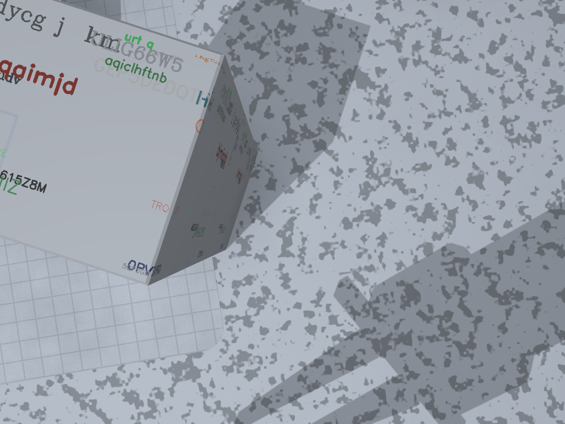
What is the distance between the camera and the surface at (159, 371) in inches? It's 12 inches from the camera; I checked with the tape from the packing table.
12
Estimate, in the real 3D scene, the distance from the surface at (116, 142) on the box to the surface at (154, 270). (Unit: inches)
1.4
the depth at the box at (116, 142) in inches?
5
